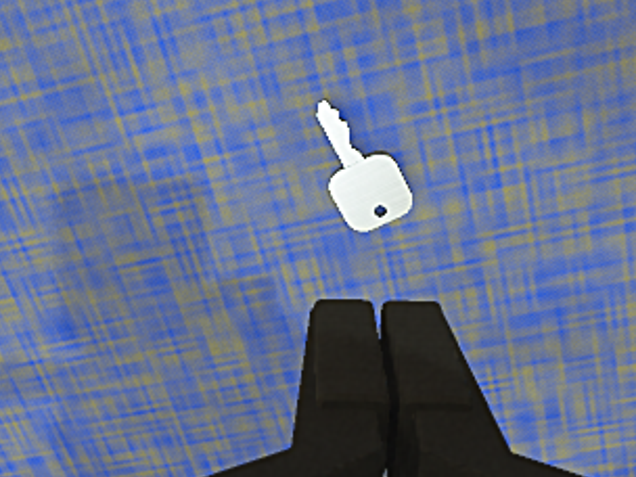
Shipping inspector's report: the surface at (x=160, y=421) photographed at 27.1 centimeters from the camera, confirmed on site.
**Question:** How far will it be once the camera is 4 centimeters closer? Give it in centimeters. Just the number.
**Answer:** 23.1

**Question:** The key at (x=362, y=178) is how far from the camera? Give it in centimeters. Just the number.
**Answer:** 22.4

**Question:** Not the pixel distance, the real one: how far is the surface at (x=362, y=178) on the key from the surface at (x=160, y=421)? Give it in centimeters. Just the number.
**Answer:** 12.1

